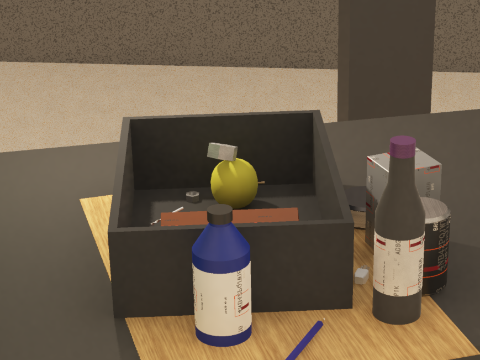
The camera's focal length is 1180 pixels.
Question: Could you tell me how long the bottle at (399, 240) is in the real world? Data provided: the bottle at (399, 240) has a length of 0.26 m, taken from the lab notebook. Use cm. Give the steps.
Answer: Real size = 26.0 cm (from the question)
So the length is 26.0 cm.
